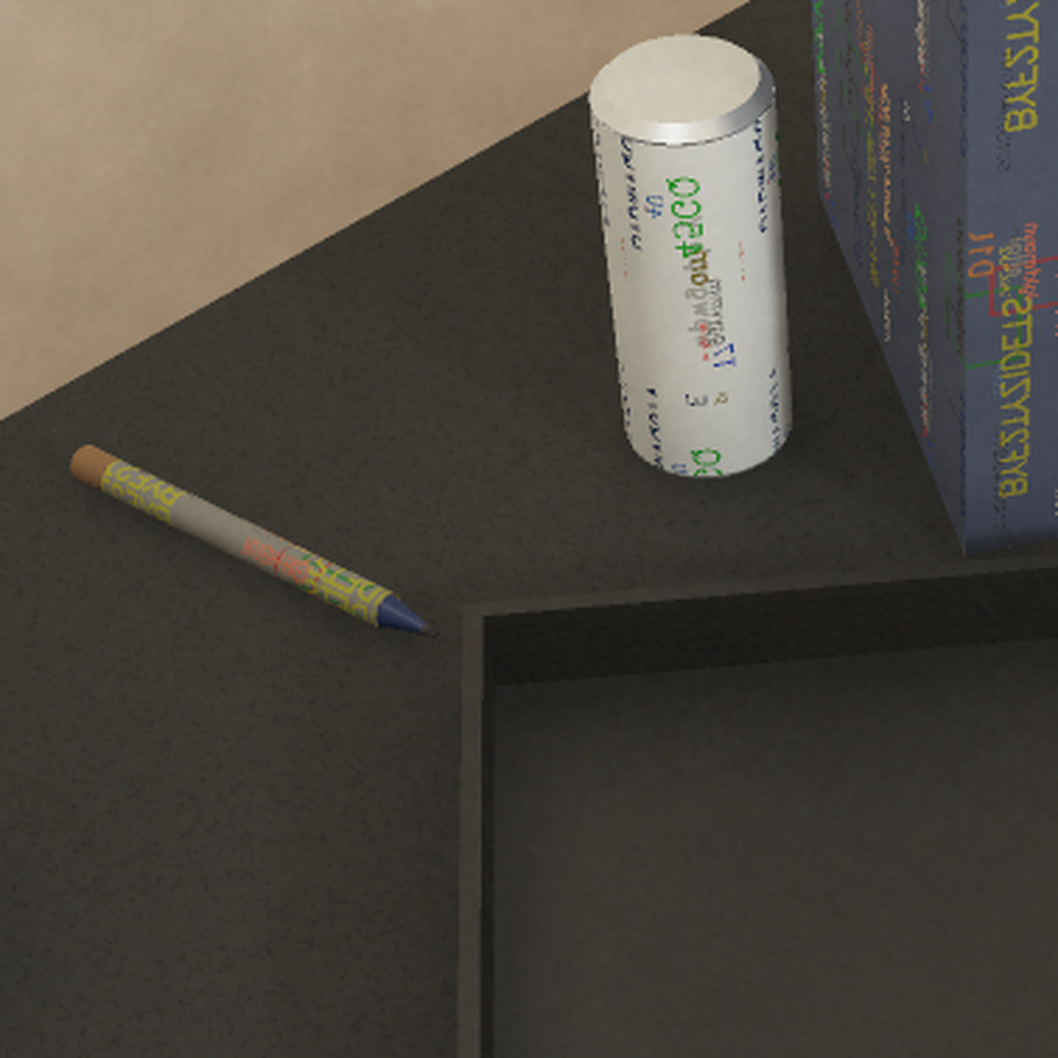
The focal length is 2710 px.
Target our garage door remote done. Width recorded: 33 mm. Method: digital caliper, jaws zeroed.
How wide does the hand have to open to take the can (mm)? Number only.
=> 51
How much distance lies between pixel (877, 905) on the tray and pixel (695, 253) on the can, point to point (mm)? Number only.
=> 198
